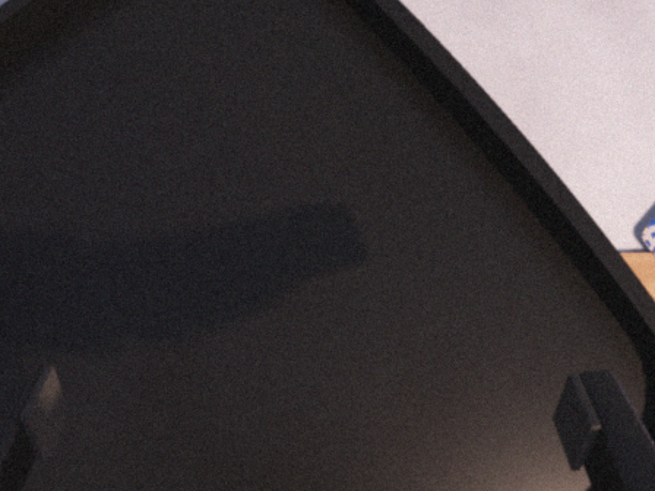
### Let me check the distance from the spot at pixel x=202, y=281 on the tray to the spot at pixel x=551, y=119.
0.129 meters

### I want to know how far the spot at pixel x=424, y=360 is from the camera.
0.178 meters

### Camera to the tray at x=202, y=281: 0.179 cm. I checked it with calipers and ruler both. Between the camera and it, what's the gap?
About 0.179 meters, going by the photo. Is 0.179 cm a typo?

